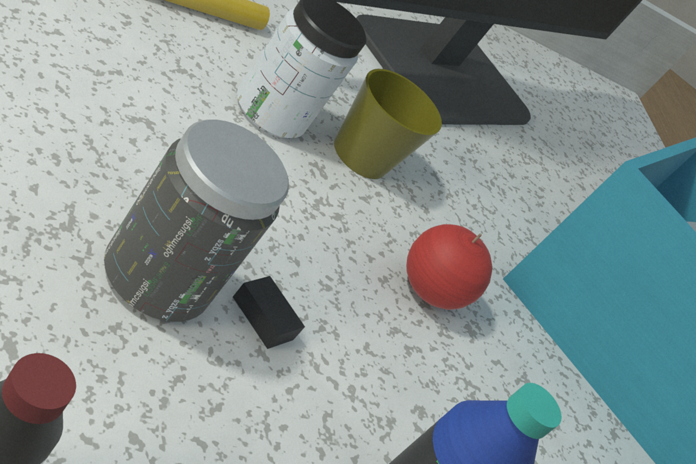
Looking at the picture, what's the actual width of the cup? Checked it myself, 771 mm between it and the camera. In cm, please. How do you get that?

Distance ≈ 77.1 cm (as stated)
Opposite edges: (350, 109), (421, 145)
Size in the image = sqrt((421 - 350)^2 + (145 - 109)^2) = 80 px
Focal length ≈ 960 px
True size = distance * size in the image / focal length = 77.1 * 80 / 960 = 6.4 cm
